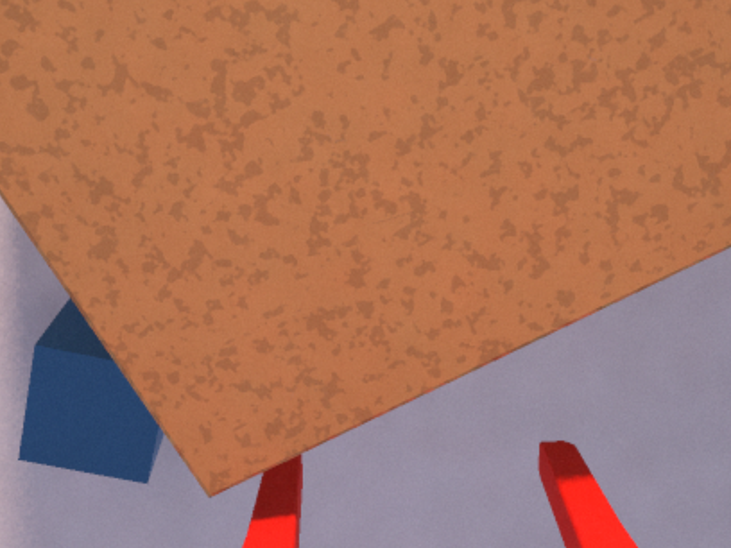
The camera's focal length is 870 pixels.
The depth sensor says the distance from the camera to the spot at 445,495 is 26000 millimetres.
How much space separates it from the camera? I think there's been a mix-up: it looks like 199 millimetres, not 26000 millimetres.
